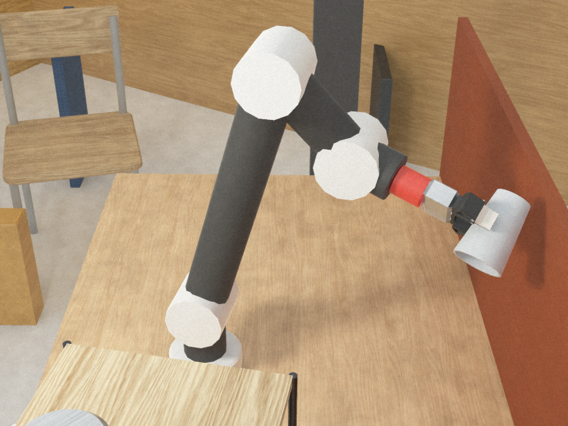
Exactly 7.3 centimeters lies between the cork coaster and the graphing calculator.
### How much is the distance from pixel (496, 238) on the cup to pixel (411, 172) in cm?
14.6 centimeters.

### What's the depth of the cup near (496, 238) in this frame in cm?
109.6 centimeters.

